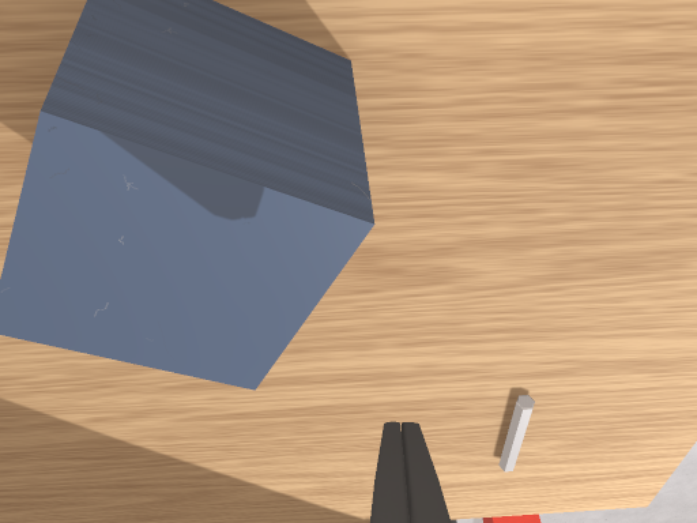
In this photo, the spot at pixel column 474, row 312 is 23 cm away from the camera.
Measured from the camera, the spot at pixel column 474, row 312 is 23 cm away.
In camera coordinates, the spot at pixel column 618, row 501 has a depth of 34.9 cm.
